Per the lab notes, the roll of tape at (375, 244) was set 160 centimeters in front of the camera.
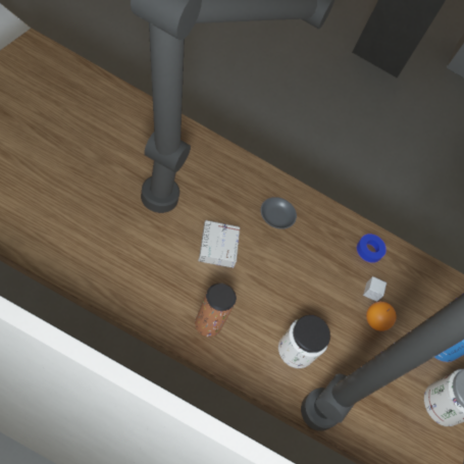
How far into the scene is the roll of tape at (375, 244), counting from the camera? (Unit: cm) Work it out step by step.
Depth ≈ 160.0 cm (from the question)
There's nothing to calculate: the depth is 160.0 cm.
